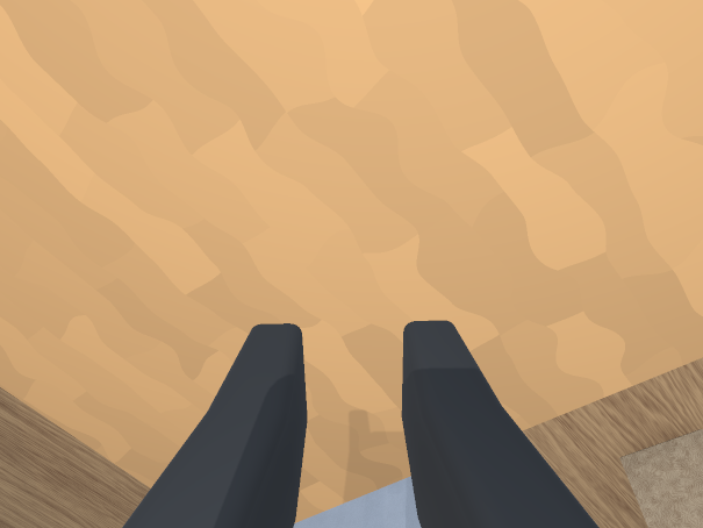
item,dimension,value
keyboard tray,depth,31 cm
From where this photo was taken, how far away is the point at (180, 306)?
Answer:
28.4 cm
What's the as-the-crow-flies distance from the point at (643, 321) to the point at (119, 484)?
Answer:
182.2 cm
